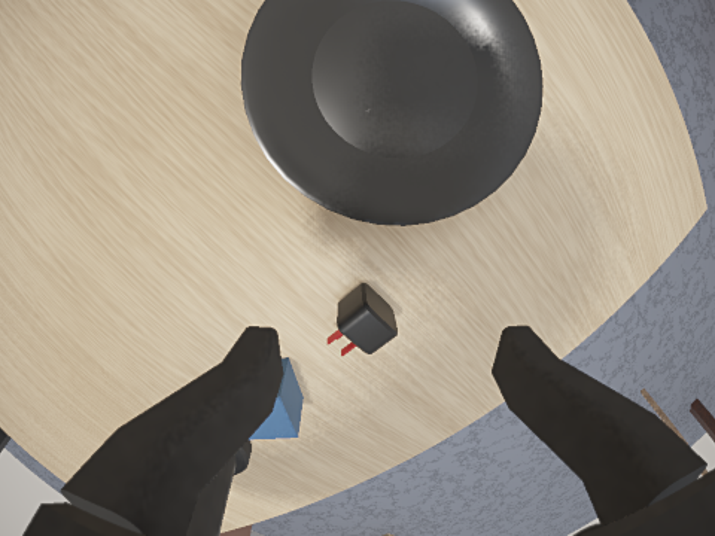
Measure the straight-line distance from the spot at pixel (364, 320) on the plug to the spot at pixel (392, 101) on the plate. 12.3 cm
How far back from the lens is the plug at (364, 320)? 18.9 cm
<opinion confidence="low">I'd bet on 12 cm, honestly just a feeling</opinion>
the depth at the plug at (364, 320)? 18.9 cm
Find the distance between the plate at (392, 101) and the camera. 16.9 cm
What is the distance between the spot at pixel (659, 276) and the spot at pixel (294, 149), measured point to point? 176.2 cm
